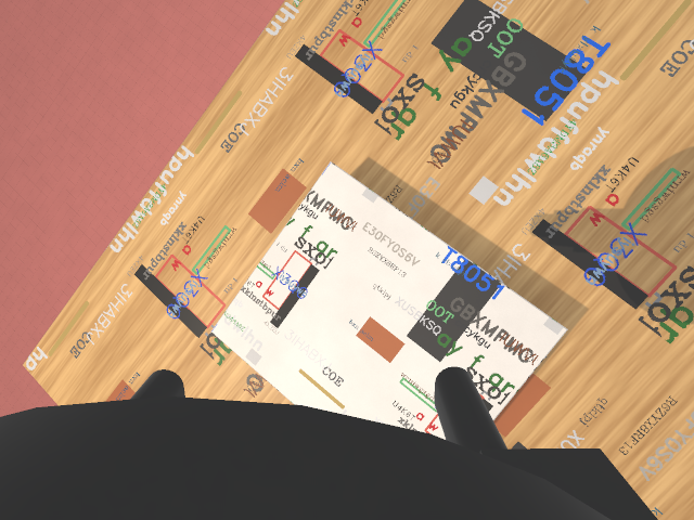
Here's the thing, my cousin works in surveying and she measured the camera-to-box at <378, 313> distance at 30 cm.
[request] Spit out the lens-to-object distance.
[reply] It's 30 cm.
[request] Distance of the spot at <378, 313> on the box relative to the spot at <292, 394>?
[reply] It comes to 8.9 cm.
